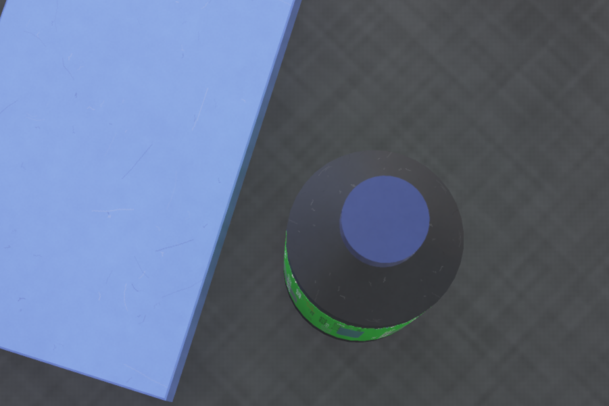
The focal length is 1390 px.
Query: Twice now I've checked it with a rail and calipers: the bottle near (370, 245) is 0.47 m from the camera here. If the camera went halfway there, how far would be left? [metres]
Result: It works out to 0.235 m.
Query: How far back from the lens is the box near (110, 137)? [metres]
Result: The camera is 0.588 m from the box near (110, 137).
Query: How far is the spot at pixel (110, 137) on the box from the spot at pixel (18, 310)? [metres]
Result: I get 0.082 m.
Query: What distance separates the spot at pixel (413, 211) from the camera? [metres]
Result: The depth is 0.472 m.
